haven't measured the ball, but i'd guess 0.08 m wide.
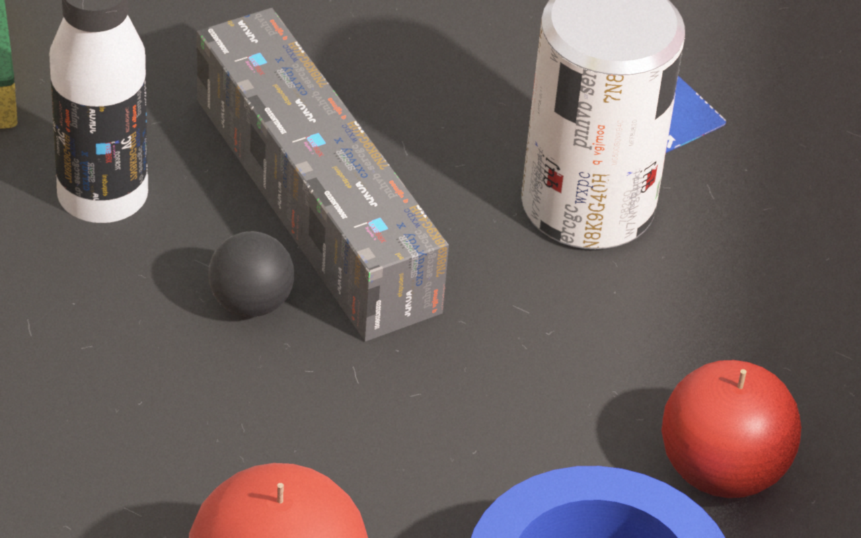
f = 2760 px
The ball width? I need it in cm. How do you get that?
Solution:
Depth ~ 127.4 cm
Endpoints: (208, 274), (293, 274)
Apparent span = 293 - 208 = 85 px
Physical span = depth * apparent span / focal length = 127.4 * 85 / 2760 = 3.9 cm
